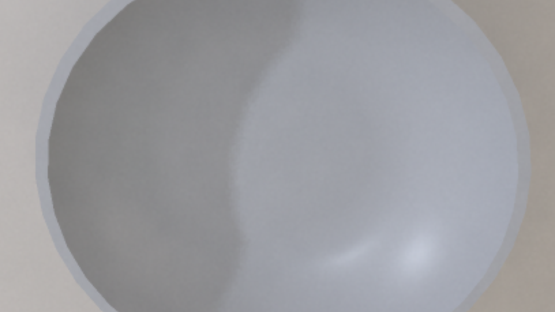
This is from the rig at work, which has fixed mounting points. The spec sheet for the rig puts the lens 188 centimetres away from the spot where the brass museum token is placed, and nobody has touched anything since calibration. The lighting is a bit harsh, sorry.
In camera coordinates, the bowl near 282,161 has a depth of 19 centimetres.
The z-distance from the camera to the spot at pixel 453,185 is 18 centimetres.
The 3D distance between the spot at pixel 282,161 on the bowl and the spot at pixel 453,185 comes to 5 centimetres.
